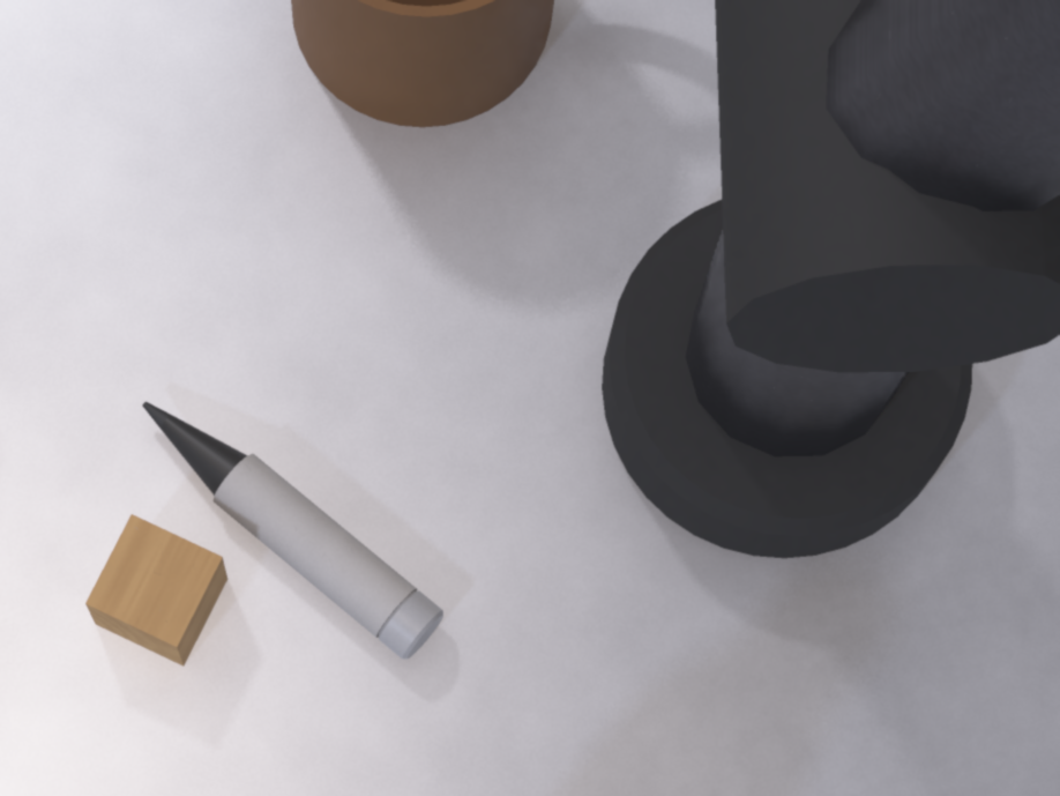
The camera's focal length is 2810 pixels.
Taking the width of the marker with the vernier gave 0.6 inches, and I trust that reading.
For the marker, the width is 0.6 inches.
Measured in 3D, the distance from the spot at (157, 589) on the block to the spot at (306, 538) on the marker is 1.5 inches.
